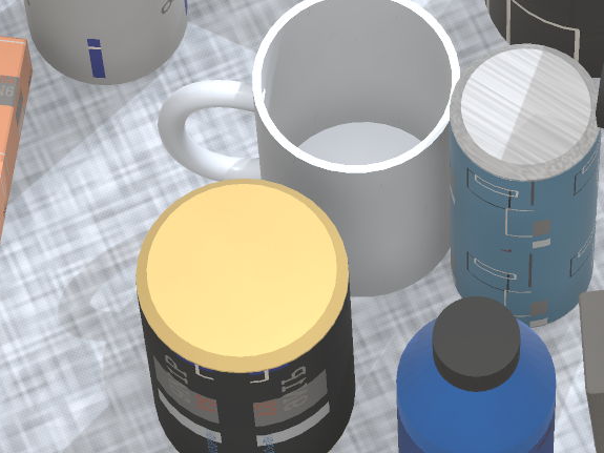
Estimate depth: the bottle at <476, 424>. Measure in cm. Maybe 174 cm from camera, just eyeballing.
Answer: 156
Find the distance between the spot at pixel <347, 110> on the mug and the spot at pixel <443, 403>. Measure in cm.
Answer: 18
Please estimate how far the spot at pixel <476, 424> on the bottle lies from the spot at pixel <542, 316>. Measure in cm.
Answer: 12
